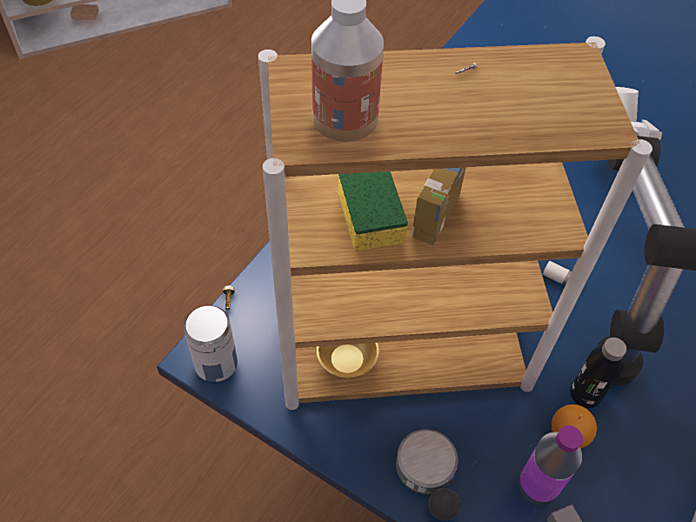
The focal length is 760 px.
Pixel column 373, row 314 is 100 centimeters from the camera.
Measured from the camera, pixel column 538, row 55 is 80.5 centimeters away.
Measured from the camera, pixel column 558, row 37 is 162.9 centimeters away.
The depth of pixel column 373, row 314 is 100 centimeters.
